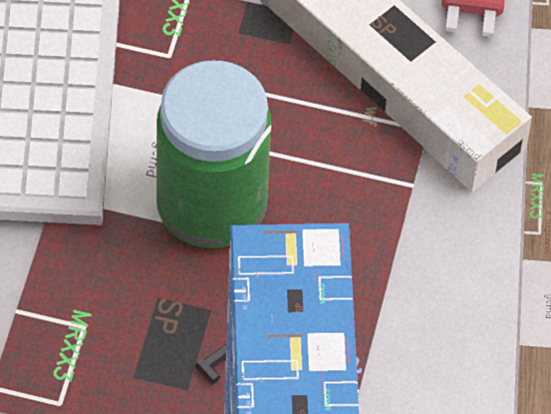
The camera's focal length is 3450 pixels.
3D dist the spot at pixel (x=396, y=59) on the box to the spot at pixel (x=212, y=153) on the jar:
0.17 m
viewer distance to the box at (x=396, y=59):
2.01 m
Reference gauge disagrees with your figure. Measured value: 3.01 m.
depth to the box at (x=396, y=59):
3.01 m
